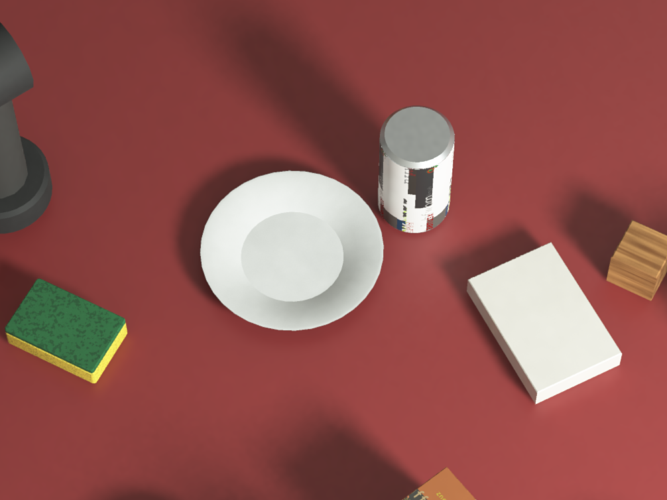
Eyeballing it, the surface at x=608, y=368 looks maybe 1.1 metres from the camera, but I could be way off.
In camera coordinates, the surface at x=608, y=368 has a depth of 2.09 metres.
